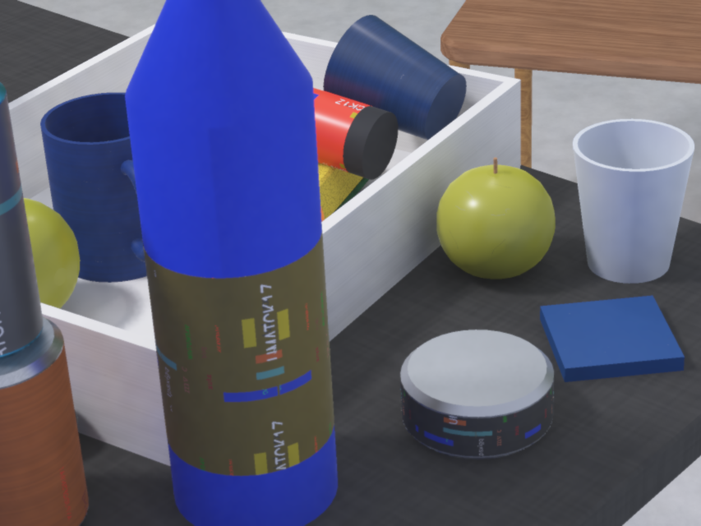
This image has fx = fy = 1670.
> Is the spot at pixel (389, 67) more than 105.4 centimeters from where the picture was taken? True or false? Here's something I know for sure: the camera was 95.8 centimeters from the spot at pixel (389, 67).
false
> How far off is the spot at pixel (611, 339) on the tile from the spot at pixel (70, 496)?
28.6 centimeters
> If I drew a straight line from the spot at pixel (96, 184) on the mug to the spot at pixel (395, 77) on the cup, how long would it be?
18.4 centimeters
